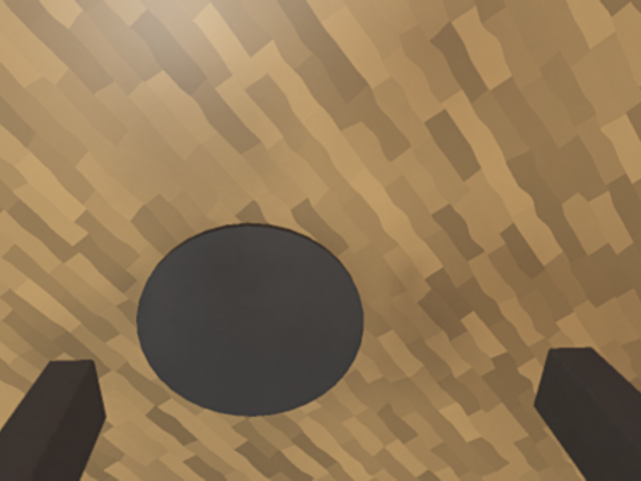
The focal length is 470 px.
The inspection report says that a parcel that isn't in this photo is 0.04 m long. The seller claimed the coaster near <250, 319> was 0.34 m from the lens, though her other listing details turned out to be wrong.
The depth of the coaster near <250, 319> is 0.196 m.
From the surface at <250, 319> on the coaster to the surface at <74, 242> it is 0.078 m.
